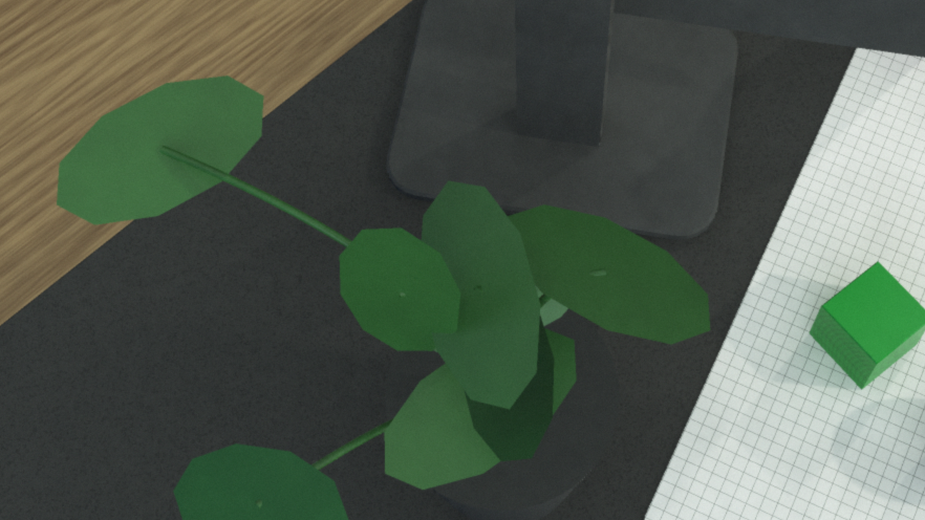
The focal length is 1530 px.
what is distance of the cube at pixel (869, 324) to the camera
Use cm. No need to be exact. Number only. 92
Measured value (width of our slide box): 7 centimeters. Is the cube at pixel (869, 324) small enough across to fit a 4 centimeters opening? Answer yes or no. no
